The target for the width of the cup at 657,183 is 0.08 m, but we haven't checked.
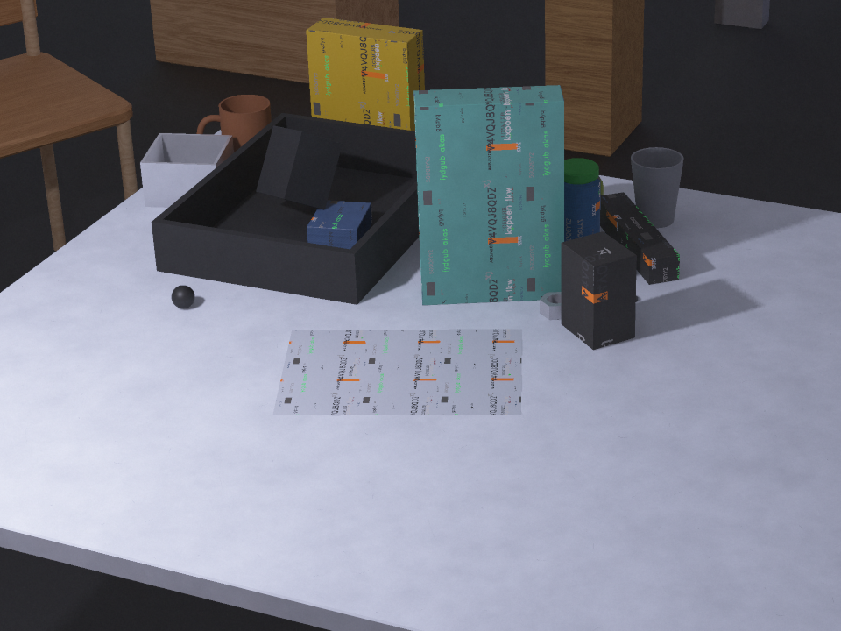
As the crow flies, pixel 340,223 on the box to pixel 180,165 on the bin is 0.27 m.
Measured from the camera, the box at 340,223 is 2.71 m away.
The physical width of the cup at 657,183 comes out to 0.06 m.
